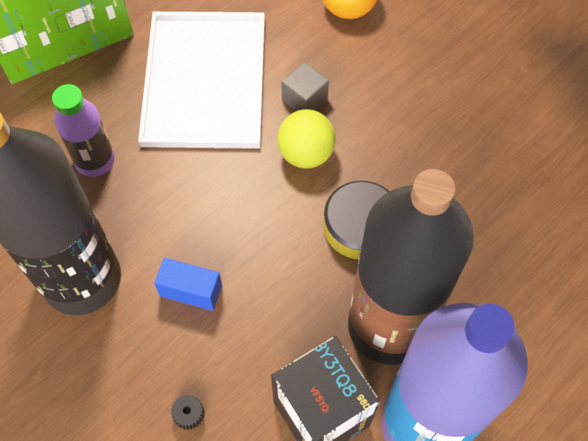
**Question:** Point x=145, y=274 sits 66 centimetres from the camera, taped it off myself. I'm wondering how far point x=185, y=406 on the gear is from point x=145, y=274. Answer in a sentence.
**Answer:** It comes to 11.8 centimetres.

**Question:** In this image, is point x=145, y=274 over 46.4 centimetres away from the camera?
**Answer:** yes

